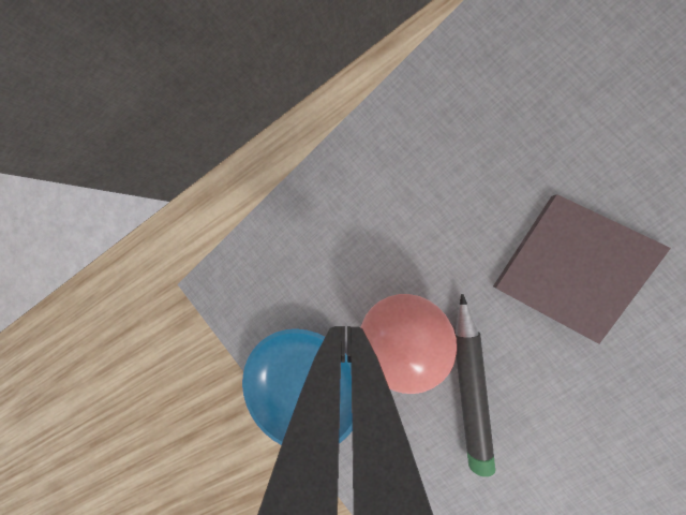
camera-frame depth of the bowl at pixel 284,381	21 centimetres
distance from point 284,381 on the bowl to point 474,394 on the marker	13 centimetres
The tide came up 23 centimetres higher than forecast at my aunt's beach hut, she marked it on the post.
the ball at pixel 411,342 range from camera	14 centimetres
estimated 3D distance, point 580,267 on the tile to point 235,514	32 centimetres
